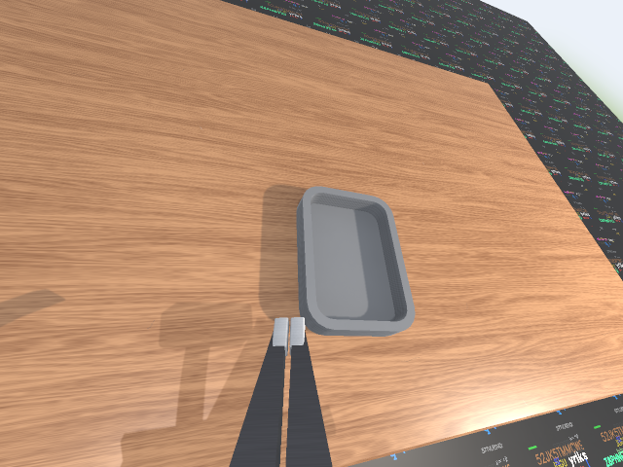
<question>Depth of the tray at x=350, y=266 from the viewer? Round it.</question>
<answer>approx. 28 centimetres</answer>
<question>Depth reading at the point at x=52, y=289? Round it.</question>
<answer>approx. 19 centimetres</answer>
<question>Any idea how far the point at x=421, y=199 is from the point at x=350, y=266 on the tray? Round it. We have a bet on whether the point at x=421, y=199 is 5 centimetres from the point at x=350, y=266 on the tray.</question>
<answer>approx. 15 centimetres</answer>
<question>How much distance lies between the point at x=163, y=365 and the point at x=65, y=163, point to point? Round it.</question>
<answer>approx. 18 centimetres</answer>
